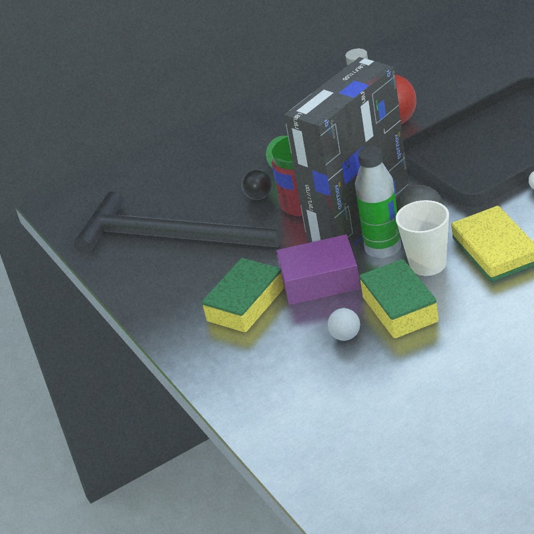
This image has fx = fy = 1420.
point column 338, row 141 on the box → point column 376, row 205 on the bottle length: 0.1 metres
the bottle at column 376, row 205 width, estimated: 0.05 metres
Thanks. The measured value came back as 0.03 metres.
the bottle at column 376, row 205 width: 0.03 metres
